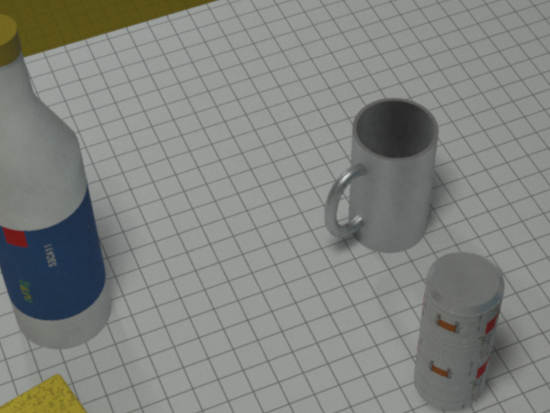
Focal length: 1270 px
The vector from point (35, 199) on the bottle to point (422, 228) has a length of 34 centimeters.
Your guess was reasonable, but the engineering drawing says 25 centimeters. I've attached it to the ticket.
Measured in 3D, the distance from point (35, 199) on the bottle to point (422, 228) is 25 centimeters.
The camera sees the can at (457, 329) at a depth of 63 centimeters.
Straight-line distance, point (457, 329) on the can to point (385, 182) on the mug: 12 centimeters.
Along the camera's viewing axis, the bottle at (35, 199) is 62 centimeters out.
